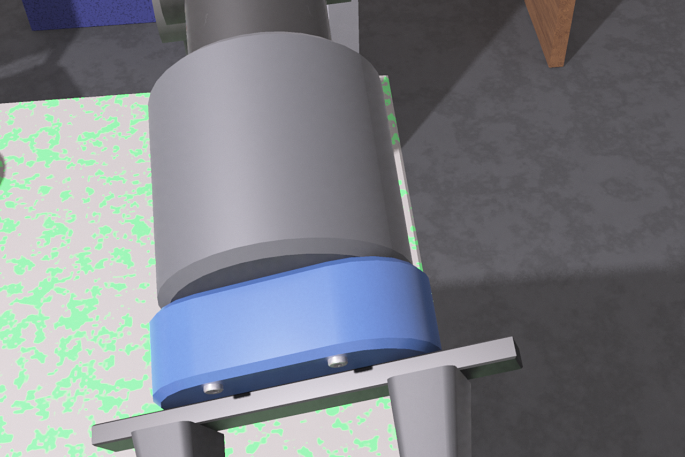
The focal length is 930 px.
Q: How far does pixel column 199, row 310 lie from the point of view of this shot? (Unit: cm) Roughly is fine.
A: 24 cm
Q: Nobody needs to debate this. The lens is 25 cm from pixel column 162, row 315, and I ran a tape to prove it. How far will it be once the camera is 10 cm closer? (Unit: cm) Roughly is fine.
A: 15 cm
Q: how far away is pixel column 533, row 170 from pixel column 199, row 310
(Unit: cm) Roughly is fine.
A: 160 cm
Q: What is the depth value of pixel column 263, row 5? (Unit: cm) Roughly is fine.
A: 28 cm
